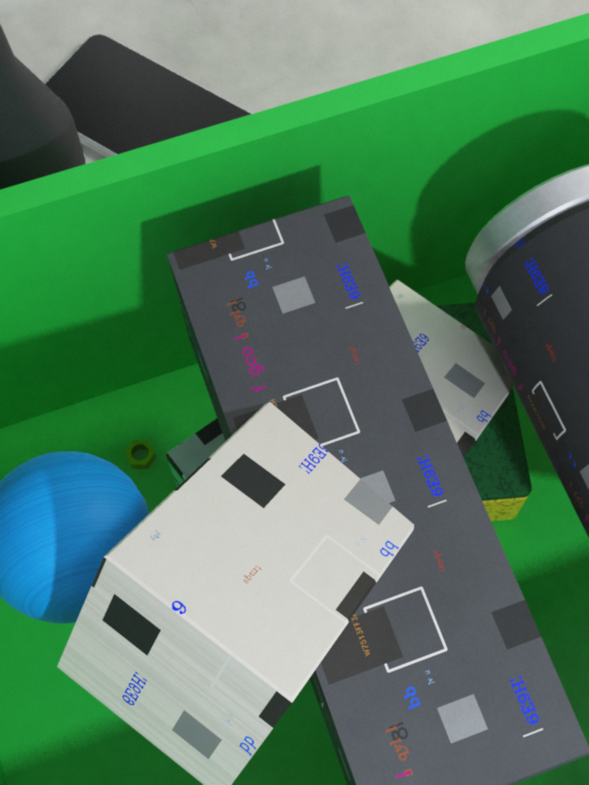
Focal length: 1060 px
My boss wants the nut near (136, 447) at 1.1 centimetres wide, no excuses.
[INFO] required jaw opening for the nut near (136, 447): 1.3 centimetres
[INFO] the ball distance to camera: 34.4 centimetres
